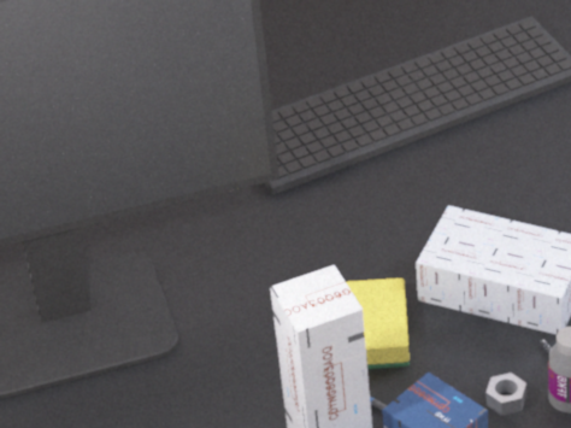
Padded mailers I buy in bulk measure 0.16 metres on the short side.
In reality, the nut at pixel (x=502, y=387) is 0.04 metres wide.
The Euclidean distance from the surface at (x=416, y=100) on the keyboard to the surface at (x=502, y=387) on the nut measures 0.49 metres.
